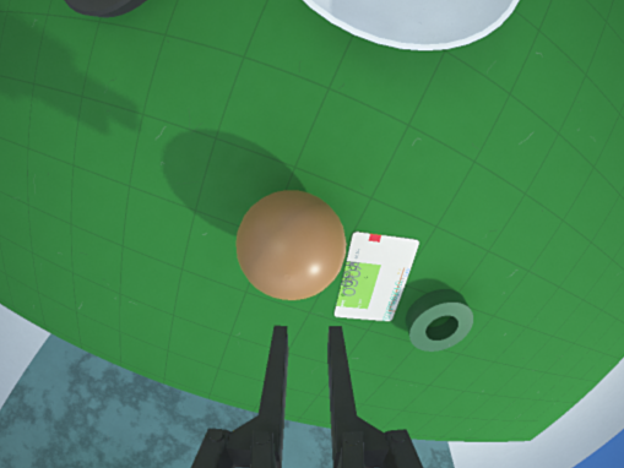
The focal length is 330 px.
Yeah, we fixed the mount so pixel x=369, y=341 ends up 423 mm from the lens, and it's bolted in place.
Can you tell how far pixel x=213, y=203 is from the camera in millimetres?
331 mm
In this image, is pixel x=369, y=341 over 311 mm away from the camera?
yes
